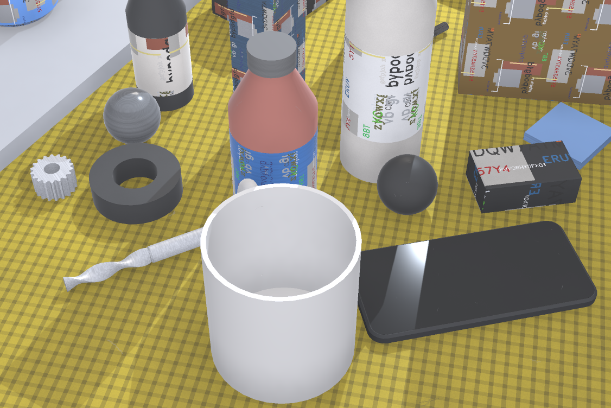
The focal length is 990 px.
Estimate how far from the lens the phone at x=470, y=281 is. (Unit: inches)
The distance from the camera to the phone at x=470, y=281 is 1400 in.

It looks closer to 25.6 in, so I'd double-check that 1400 in.

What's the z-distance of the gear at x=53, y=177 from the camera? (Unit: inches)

27.7 in.

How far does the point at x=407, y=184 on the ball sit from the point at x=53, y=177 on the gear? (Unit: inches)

9.8 in.

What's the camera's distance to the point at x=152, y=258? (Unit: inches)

26.1 in.

